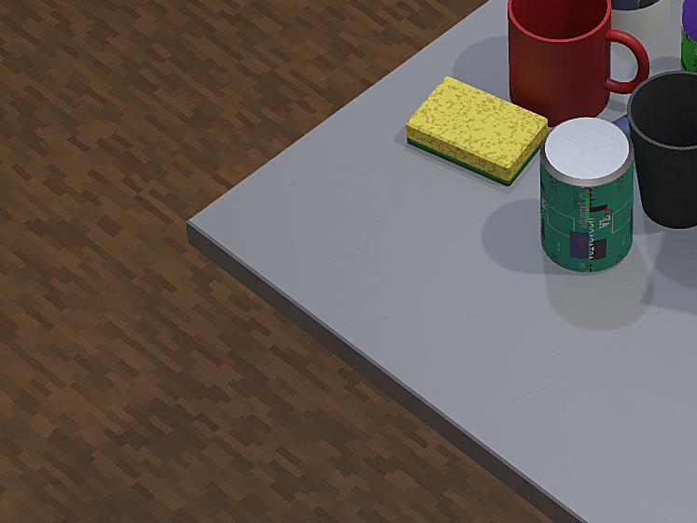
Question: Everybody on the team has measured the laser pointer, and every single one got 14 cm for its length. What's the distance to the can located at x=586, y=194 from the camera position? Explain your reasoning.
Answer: Physical size ≈ 12.6 cm
Edge pixels: (586, 118), (586, 272)
Size in the image = 272 − 118 = 154 px
Focal length ≈ 3720 px
Distance from the camera = focal length × physical size ÷ size in the image = 3720 × 12.6 ÷ 154 = 304.4 cm
